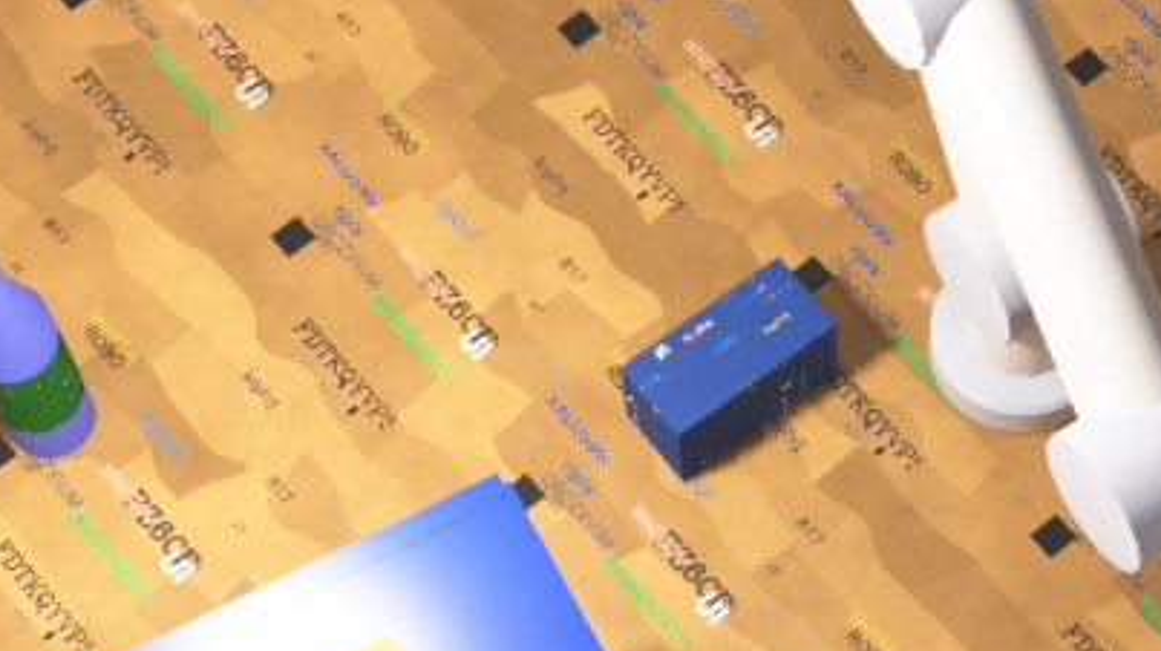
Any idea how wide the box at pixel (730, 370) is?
approximately 0.08 meters
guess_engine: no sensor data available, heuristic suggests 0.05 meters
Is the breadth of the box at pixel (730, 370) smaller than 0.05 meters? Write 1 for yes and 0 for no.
0
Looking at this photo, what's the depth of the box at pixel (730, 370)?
approximately 2.18 meters
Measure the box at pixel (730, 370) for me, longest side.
approximately 0.14 meters
